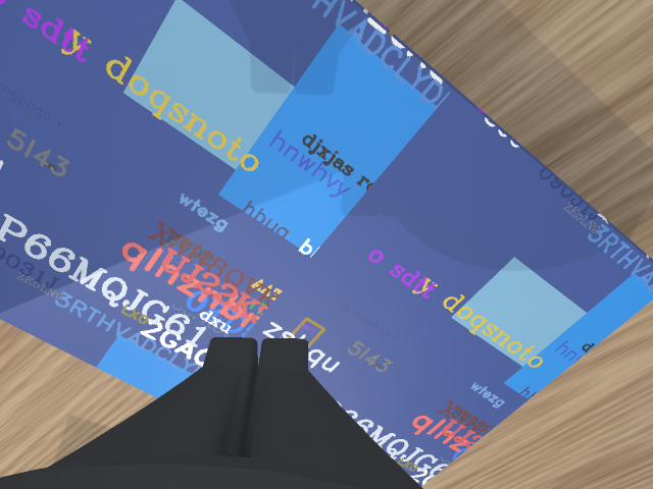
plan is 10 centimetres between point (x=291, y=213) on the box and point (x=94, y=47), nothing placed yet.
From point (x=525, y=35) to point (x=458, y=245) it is 6.8 centimetres.
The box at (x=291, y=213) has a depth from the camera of 14.5 centimetres.
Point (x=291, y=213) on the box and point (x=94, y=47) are 6.7 centimetres apart.
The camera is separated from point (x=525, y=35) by 15.1 centimetres.
